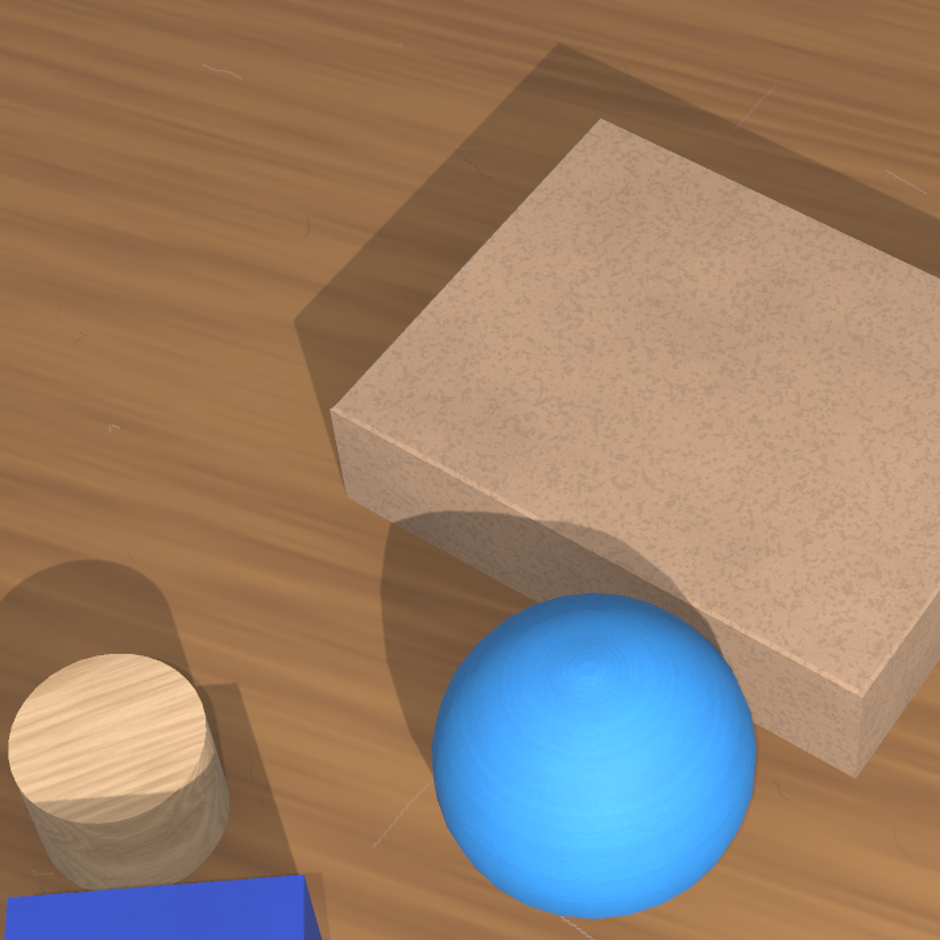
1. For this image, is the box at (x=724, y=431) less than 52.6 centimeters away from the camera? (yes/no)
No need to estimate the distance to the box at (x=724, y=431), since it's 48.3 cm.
yes
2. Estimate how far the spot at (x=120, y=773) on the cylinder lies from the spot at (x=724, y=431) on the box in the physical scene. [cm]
Straight line: 12.6 centimeters.
